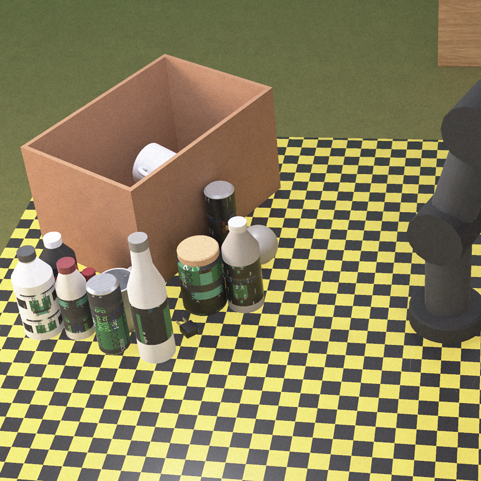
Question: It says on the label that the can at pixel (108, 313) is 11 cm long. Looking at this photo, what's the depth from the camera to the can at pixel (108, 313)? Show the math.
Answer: Real size ~ 11.0 cm (your figure)
Edge pixels: (100, 273), (116, 354)
Size in pixels = sqrt((116 - 100)**2 + (354 - 273)**2) = 83 px
Focal length ~ 1160 px
Distance = focal length * real size / size in pixels = 1160 * 11.0 / 83 = 153.7 cm
